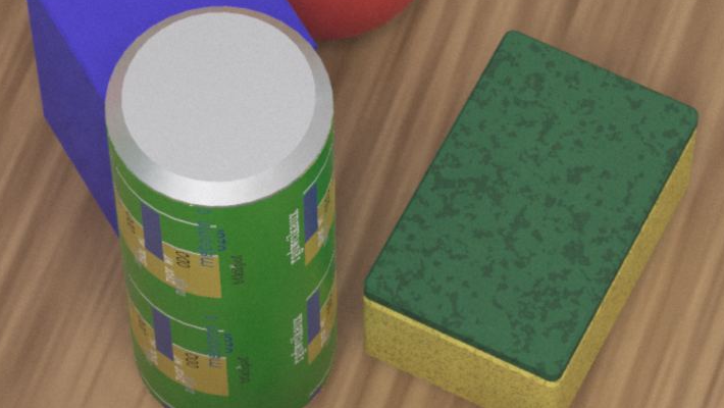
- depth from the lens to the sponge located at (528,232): 103.3 cm
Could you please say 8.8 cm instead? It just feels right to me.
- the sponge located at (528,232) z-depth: 103.3 cm
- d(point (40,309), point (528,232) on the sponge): 13.3 cm
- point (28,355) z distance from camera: 106.1 cm
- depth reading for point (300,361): 102.3 cm
